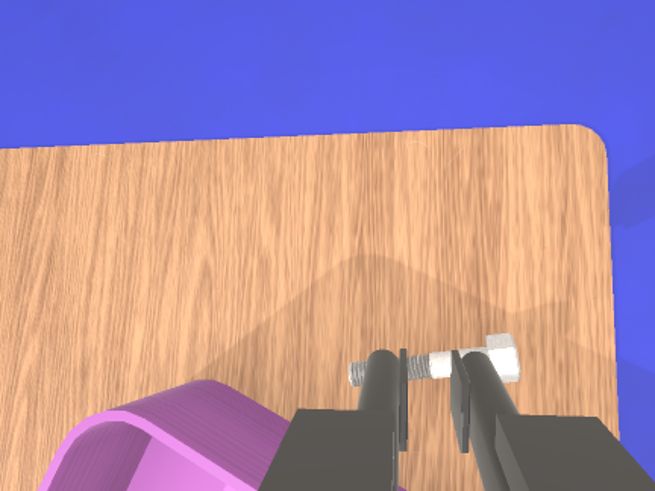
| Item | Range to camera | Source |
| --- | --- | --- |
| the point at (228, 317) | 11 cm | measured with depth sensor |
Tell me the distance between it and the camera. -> 11 cm.
